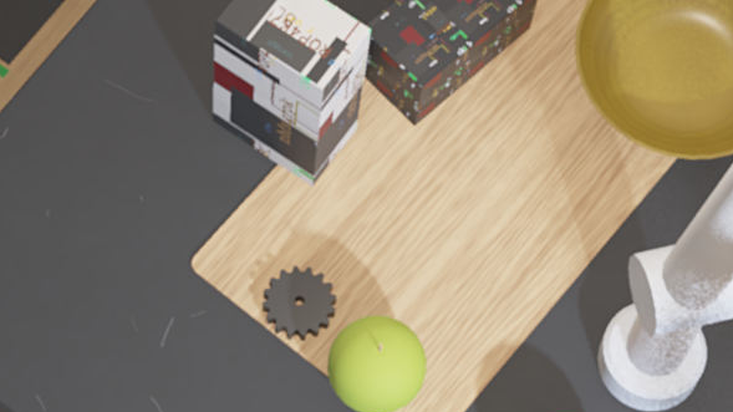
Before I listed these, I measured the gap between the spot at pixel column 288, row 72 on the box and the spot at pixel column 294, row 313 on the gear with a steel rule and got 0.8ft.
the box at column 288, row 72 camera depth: 7.7ft
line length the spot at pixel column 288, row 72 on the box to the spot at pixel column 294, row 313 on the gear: 0.8ft
